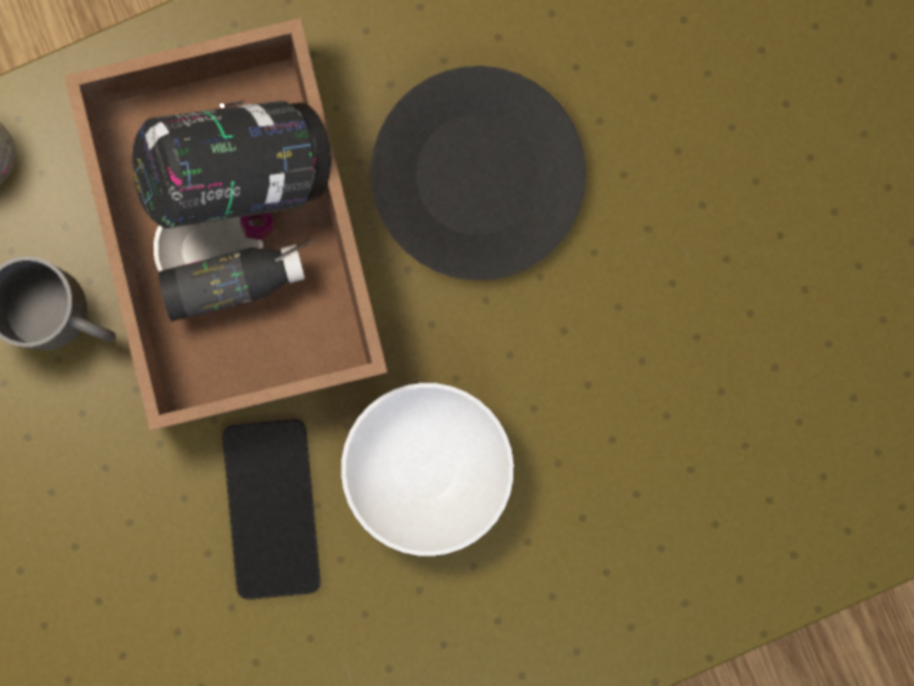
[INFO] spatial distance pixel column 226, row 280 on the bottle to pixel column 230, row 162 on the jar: 0.4 feet
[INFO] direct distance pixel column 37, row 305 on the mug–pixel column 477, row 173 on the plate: 1.3 feet
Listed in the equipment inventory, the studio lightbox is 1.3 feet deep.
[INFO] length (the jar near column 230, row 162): 0.5 feet
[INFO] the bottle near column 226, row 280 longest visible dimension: 0.4 feet
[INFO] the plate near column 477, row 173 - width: 0.6 feet
